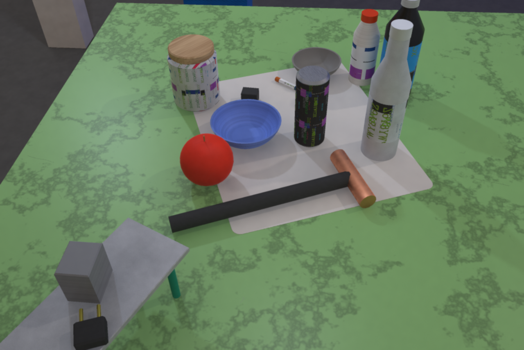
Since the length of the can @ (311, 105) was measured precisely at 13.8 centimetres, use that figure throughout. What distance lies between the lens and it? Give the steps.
True span: about 13.8 cm (your figure)
Endpoints: (310, 147), (313, 65)
Apparent span = sqrt((313 - 310)^2 + (147 - 65)^2) = 82 px
Focal length: about 510 px
Distance = focal length * true span / apparent span = 510 * 13.8 / 82 = 85.8 cm
